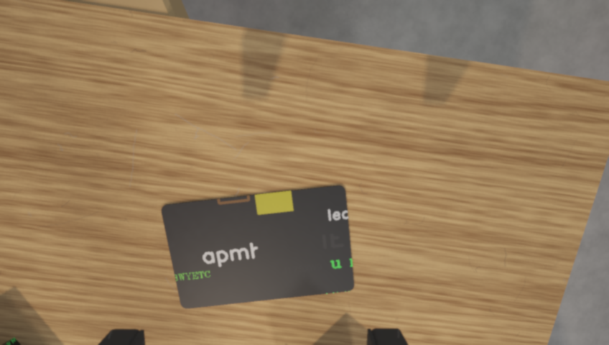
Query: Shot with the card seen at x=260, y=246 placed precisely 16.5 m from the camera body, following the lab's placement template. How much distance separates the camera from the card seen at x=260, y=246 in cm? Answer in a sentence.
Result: About 16.5 cm, going by the photo. Is 16.5 m a typo?
